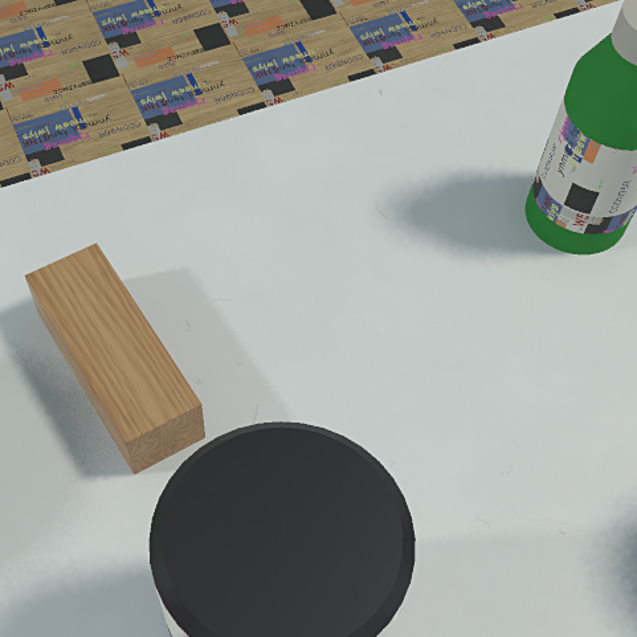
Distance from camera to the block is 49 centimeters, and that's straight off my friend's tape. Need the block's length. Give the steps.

Depth ≈ 49.0 cm (as stated)
Edge pixels: (59, 259), (175, 452)
Apparent size = √((175 − 59)² + (452 − 259)²) = 225 px
Focal length ≈ 980 px
True size = depth × apparent size ÷ focal length = 49.0 × 225 ÷ 980 = 11.2 cm
